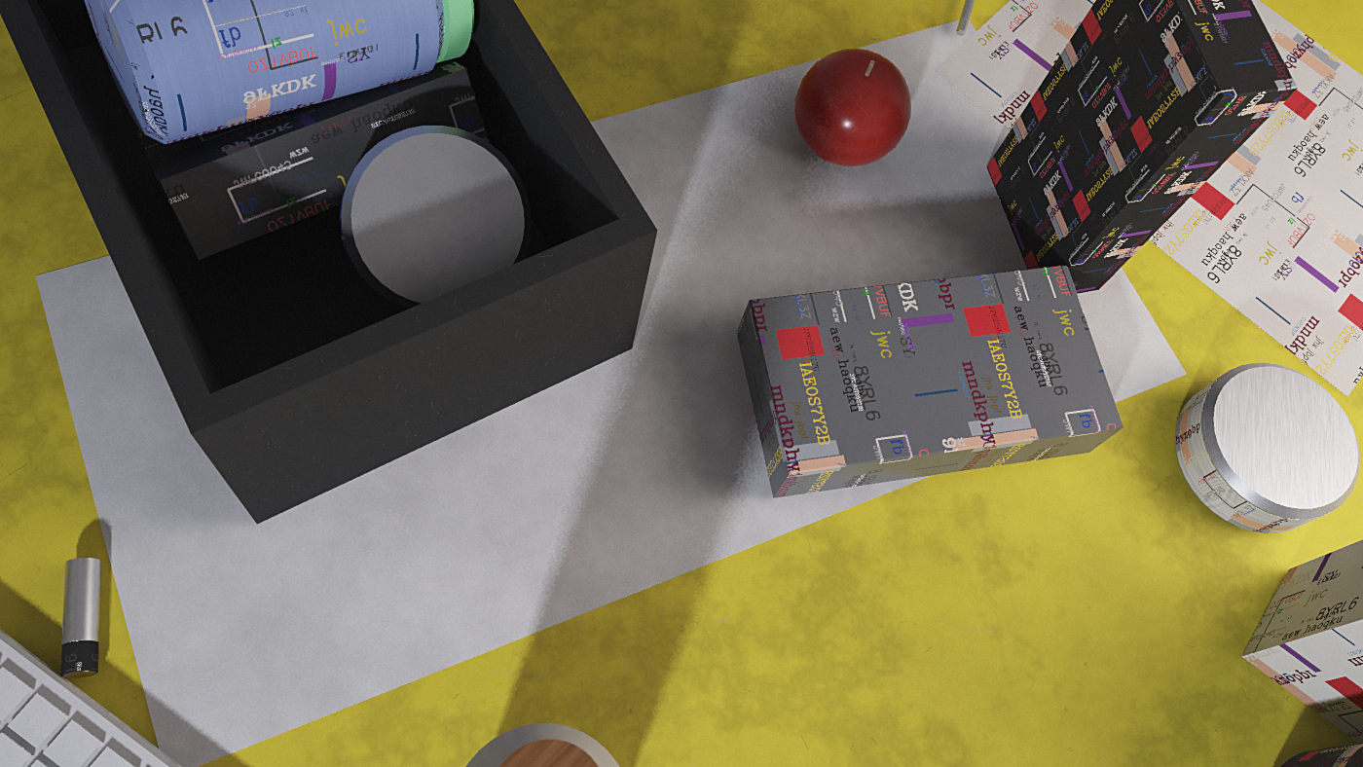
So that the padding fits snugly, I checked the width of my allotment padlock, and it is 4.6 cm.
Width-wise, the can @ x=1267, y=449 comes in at 8.7 cm.
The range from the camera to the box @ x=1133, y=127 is 53.5 cm.
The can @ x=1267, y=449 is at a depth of 58.5 cm.
